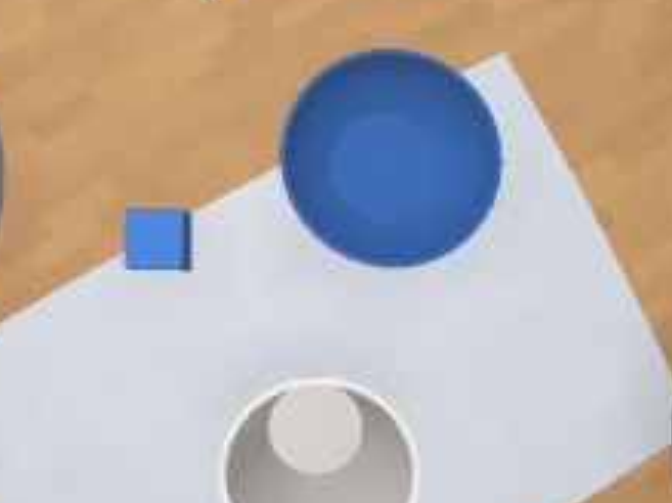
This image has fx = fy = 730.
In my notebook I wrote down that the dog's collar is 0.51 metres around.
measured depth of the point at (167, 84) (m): 0.405
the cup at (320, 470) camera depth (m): 0.392
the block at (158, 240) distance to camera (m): 0.368
